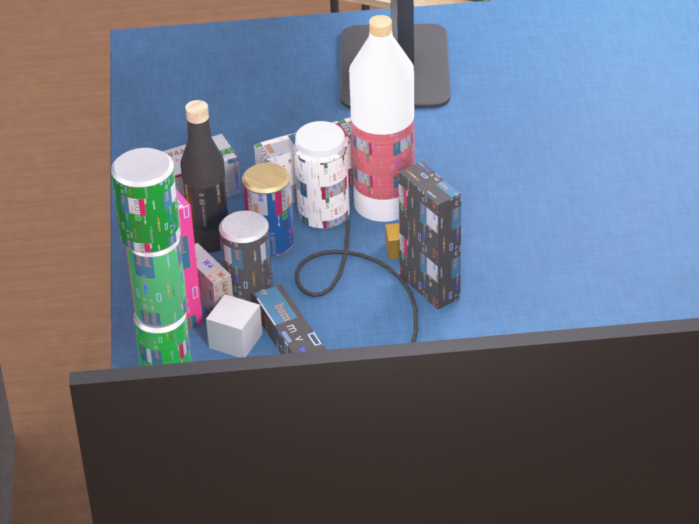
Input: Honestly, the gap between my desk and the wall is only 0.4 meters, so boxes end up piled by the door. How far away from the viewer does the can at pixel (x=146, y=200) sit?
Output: About 2.3 meters.
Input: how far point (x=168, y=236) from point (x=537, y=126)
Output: About 0.8 meters.
